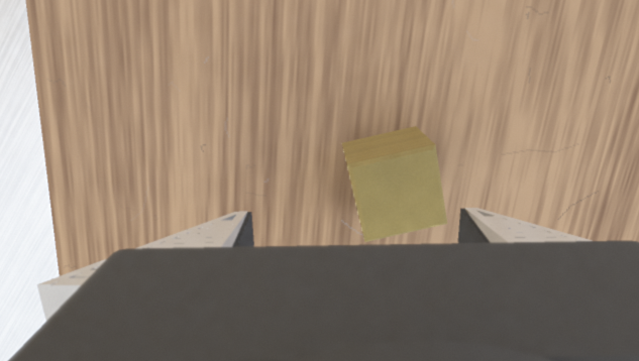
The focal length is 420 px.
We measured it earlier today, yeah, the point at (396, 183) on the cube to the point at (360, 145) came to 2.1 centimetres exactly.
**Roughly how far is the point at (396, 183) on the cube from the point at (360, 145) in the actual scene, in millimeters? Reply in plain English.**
21 millimeters

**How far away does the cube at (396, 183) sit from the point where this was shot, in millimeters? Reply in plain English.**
Depth: 130 millimeters.

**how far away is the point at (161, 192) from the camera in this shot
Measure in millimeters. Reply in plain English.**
159 millimeters.

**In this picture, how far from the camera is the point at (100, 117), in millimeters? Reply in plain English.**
The depth is 149 millimeters.

